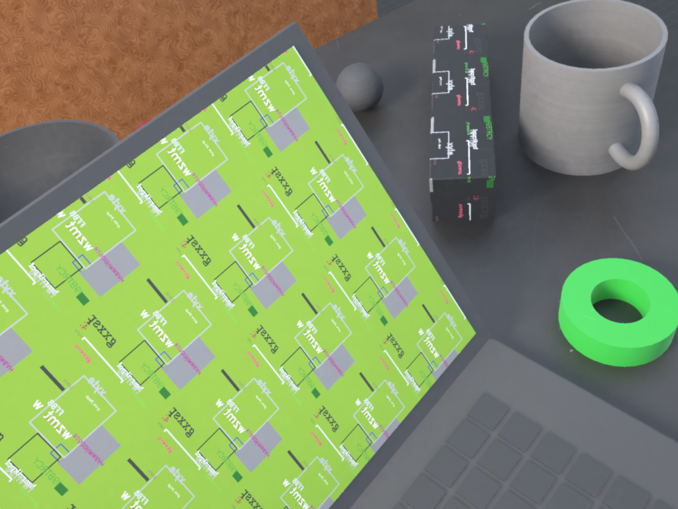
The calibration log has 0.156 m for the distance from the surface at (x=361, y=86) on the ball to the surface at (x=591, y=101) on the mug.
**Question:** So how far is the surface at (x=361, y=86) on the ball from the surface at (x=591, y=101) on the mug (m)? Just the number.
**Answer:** 0.156

